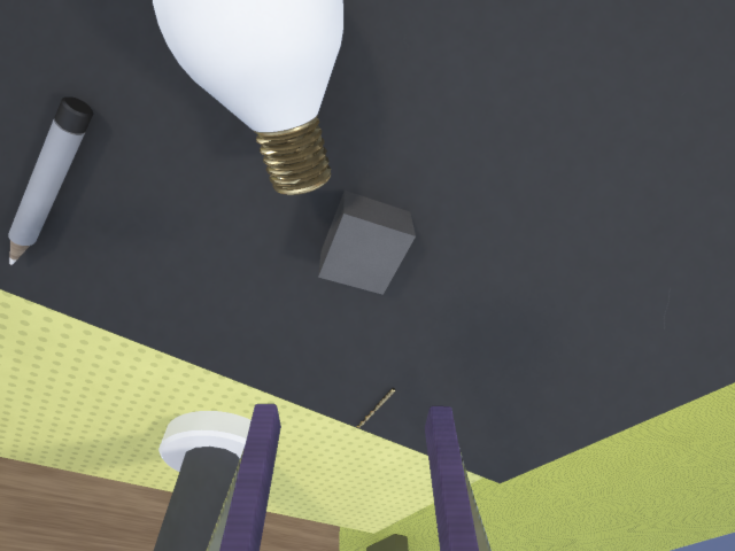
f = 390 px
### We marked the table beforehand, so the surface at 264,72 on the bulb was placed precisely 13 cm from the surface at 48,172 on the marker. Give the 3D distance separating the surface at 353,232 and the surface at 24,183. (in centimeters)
Straight line: 16.2 cm.

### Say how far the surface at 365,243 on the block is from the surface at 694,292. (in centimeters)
Straight line: 22.1 cm.

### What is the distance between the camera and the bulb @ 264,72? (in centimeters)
The camera is 11.2 cm from the bulb @ 264,72.

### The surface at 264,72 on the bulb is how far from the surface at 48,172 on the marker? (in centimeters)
13 cm, as you mentioned.

